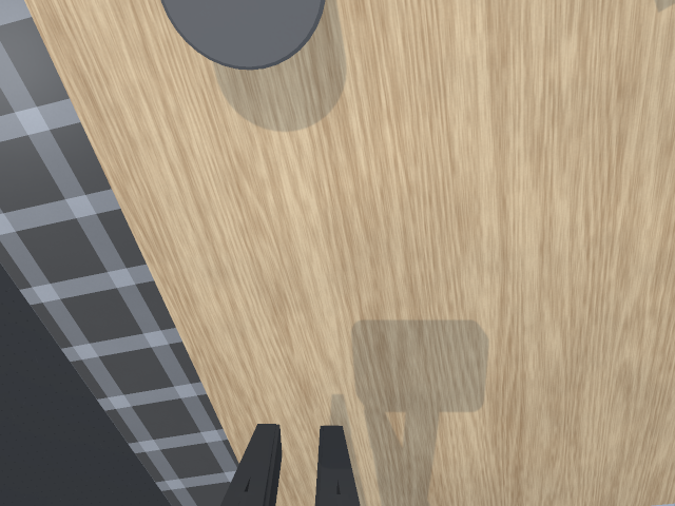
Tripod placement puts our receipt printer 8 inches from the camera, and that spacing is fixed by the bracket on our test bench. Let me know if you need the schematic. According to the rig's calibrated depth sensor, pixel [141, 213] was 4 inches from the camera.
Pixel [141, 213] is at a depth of 4 inches.
